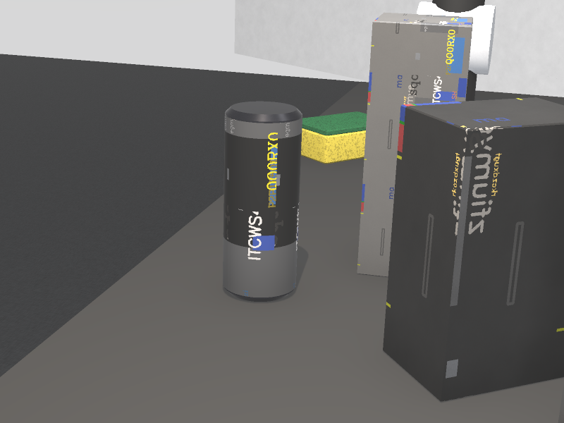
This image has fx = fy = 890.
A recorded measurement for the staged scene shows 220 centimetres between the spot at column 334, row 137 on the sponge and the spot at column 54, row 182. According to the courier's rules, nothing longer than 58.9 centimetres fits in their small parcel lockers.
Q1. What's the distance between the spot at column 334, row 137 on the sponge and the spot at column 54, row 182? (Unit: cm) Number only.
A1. 220

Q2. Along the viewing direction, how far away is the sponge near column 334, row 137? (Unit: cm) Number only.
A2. 96.2

